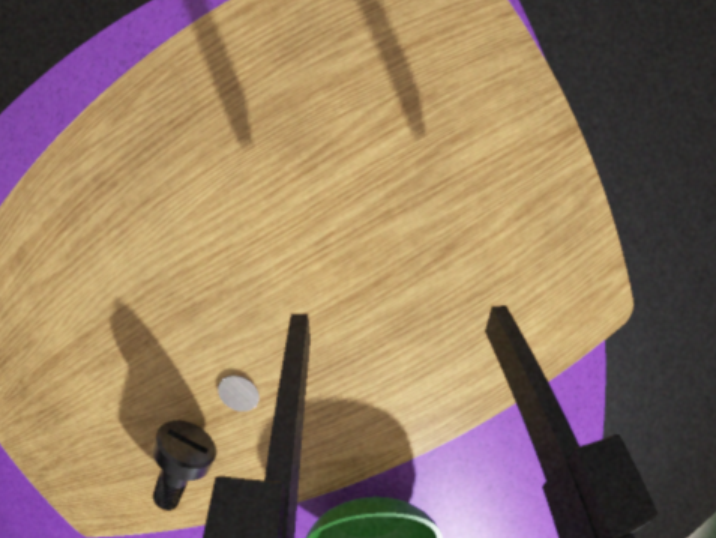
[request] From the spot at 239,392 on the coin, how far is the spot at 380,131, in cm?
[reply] 16 cm
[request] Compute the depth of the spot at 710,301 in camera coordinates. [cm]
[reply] 111 cm
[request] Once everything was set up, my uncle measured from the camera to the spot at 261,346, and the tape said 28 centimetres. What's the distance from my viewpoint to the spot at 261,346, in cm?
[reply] 28 cm
